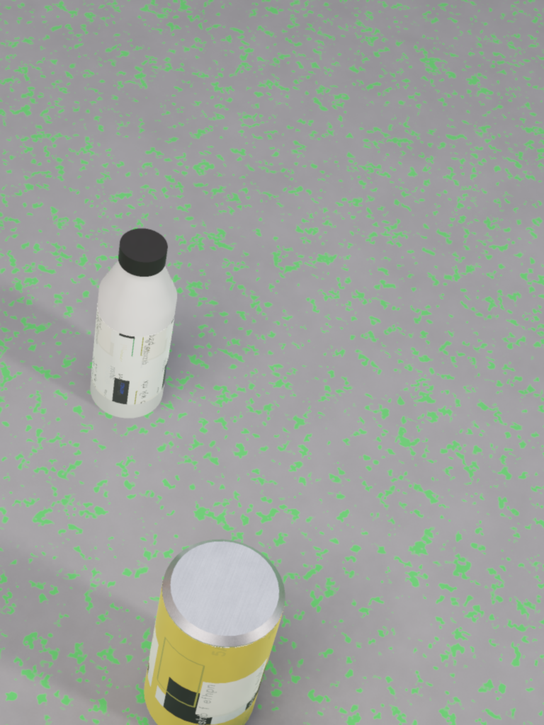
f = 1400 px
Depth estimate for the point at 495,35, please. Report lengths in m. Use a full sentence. Along the camera's viewing axis, the point at 495,35 is 1.324 metres out.
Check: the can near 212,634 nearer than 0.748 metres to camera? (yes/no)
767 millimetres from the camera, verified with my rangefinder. No.
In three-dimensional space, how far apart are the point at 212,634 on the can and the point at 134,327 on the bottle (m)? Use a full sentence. The straight-line distance between the point at 212,634 on the can and the point at 134,327 on the bottle is 0.256 metres.
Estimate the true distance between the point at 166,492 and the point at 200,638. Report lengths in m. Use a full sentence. As the crow flies, the point at 166,492 to the point at 200,638 is 0.226 metres.
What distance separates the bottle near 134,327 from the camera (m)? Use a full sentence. Seen from the camera, the bottle near 134,327 lies at a depth of 0.945 metres.
